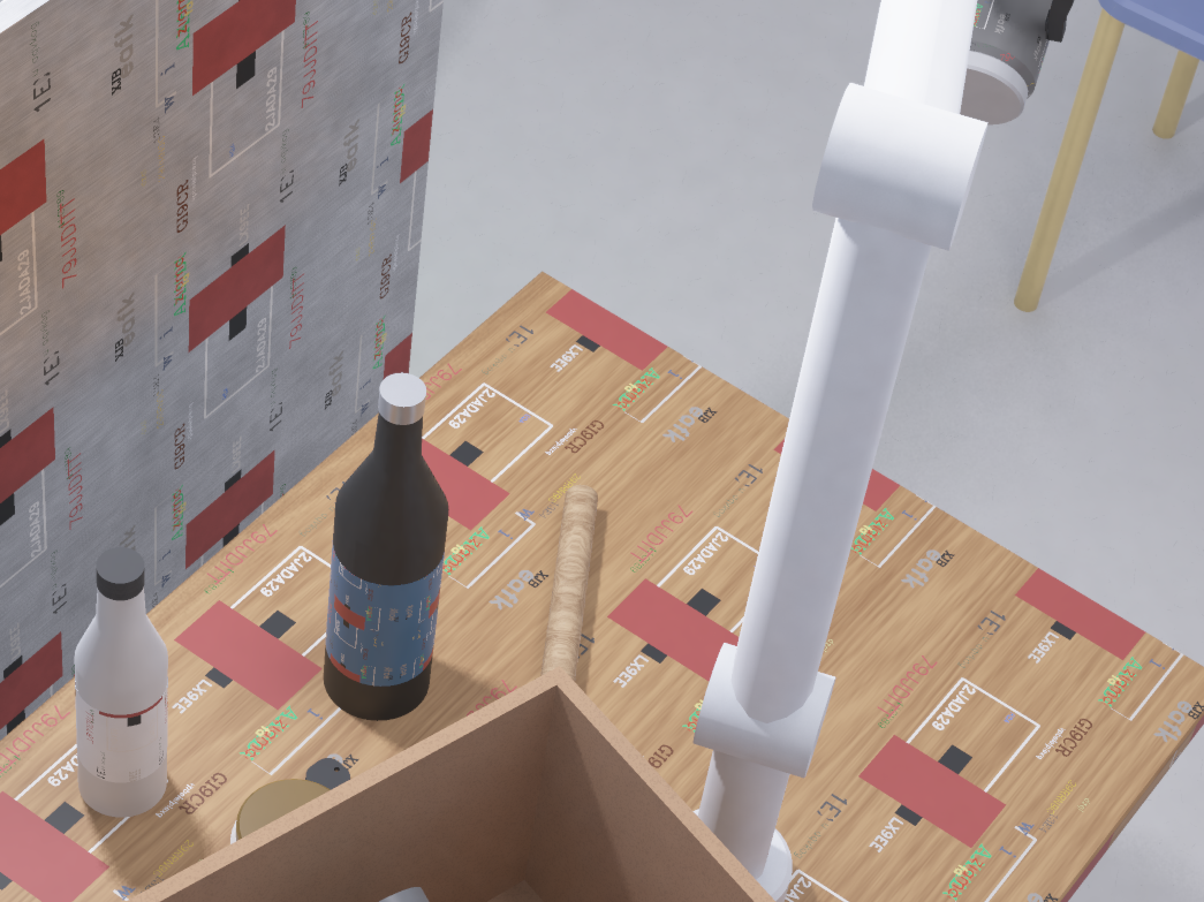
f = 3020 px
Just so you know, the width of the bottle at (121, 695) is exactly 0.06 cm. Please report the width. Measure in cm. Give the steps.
0.06 cm can't be right, so I'll go by the picture.
Depth: about 196.1 cm
Opposite edges: (75, 682), (167, 682)
Apparent size = 167 - 75 = 92 px
Actual size = depth * apparent size / focal length = 196.1 * 92 / 3020 = 6.0 cm
